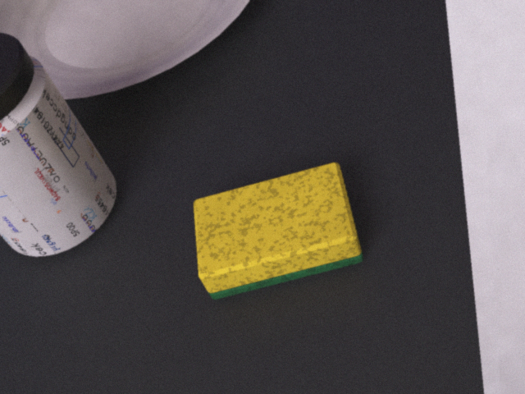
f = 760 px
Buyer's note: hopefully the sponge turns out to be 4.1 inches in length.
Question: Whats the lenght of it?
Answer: 3.5 inches

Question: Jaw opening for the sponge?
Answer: 2.4 inches

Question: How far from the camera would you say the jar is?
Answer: 16 inches

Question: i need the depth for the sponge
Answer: 16.3 inches

